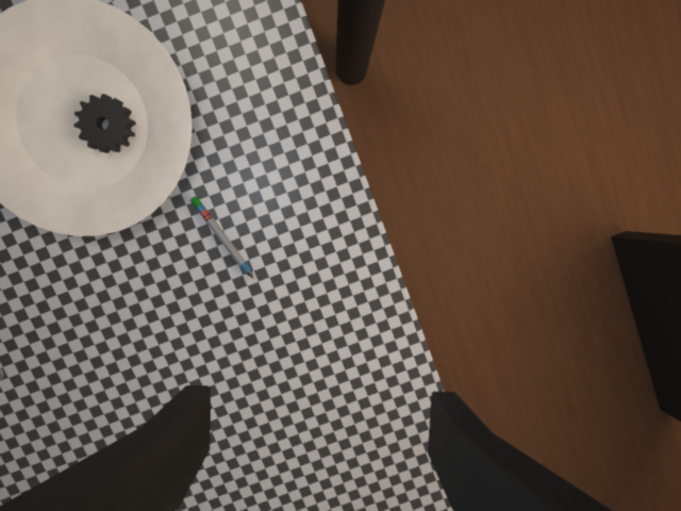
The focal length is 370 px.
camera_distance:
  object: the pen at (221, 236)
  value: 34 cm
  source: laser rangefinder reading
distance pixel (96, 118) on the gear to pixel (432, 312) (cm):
87.9
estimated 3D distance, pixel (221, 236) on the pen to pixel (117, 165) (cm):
11.3
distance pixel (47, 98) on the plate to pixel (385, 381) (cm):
40.7
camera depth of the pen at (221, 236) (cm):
34
